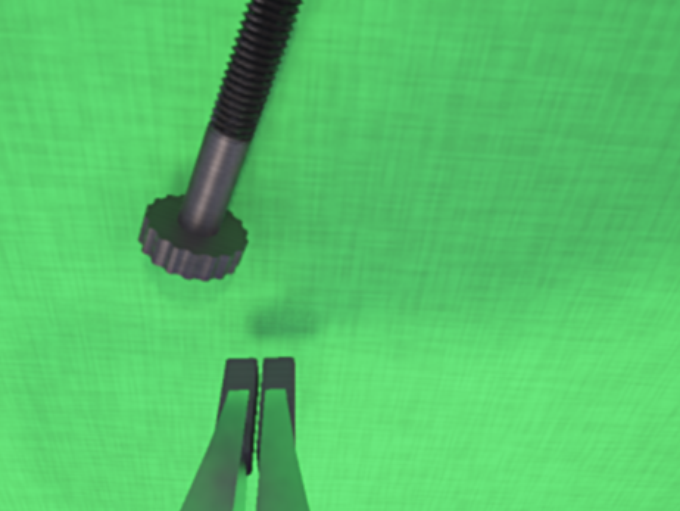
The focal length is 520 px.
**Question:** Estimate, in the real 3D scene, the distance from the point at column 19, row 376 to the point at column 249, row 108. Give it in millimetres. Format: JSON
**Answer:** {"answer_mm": 95}

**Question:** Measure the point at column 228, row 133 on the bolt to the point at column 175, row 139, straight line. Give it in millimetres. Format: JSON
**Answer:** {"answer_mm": 18}

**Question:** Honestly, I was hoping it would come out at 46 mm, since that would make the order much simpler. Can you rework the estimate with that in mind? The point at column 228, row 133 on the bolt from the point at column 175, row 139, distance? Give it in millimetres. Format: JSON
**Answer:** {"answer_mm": 18}

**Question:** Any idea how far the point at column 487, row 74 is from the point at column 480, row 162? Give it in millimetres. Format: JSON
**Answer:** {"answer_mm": 17}

